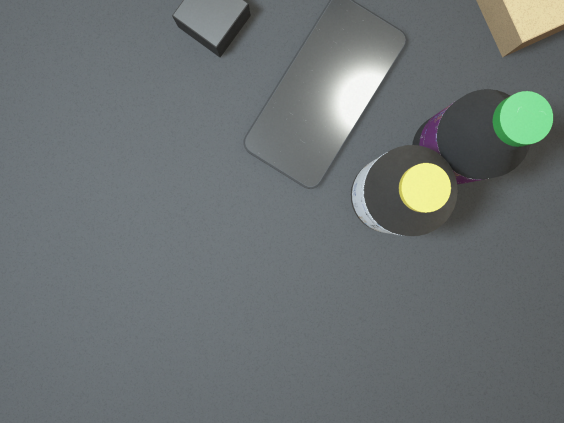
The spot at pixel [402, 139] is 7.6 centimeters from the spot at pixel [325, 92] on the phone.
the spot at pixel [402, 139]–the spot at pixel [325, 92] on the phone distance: 7.6 centimeters
